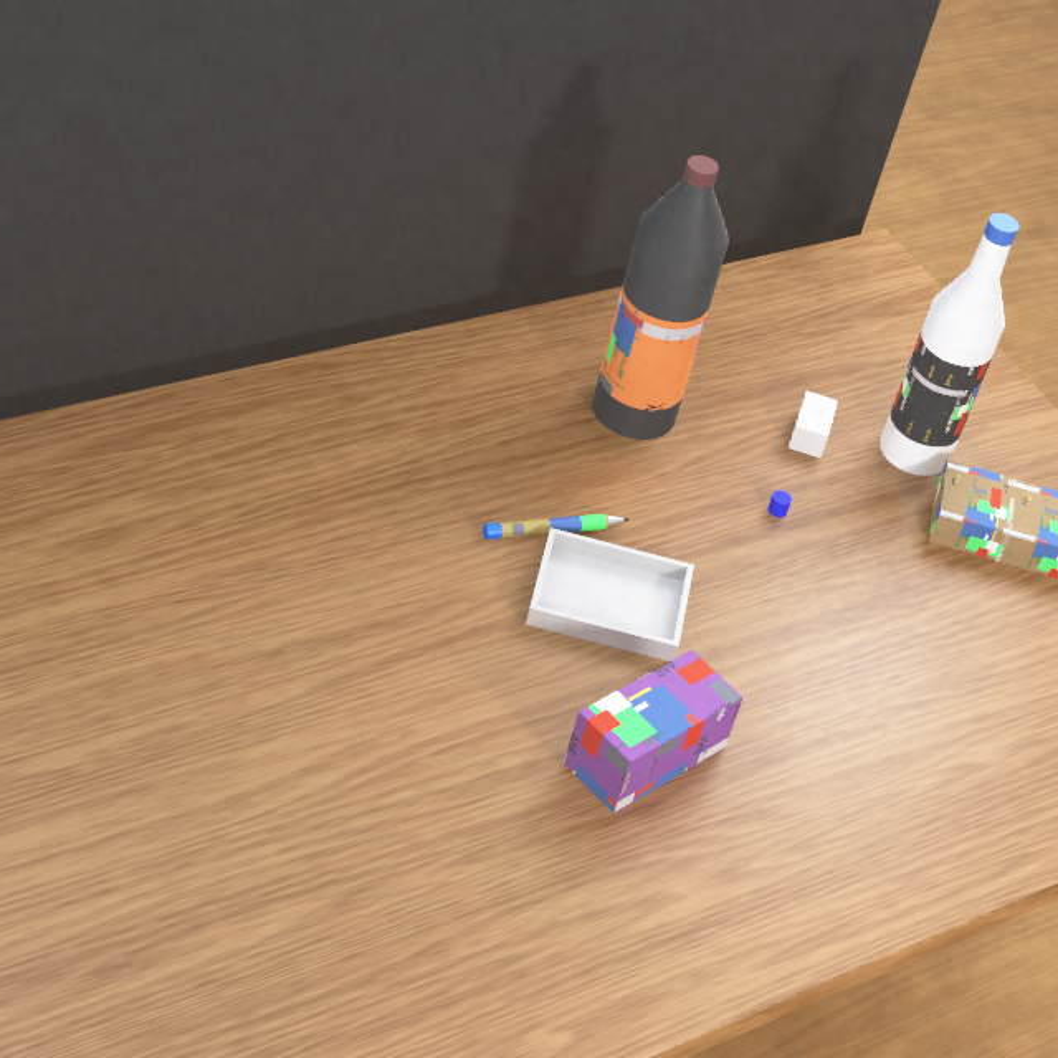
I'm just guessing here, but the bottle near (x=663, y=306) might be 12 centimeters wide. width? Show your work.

Depth ≈ 234.2 cm
Edges: (623, 284), (707, 308)
Size in pixels = √((707 - 623)² + (308 - 284)²) = 87 px
Focal length ≈ 2420 px
Physical size = depth · size in pixels / focal length = 234.2 · 87 / 2420 = 8.4 cm
